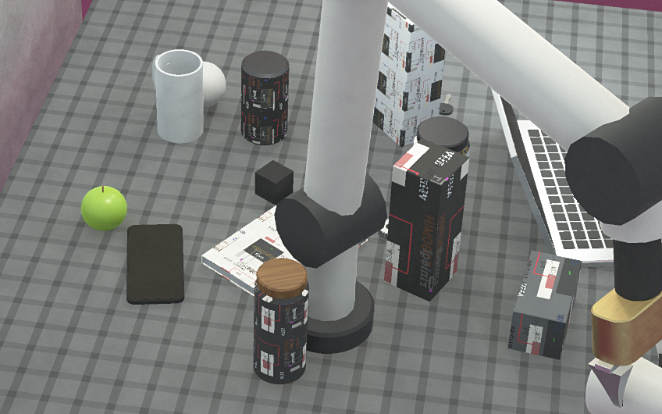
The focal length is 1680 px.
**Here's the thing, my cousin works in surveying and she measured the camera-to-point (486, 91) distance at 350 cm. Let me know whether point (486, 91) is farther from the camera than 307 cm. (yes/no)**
yes

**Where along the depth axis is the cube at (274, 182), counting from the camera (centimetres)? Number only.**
315

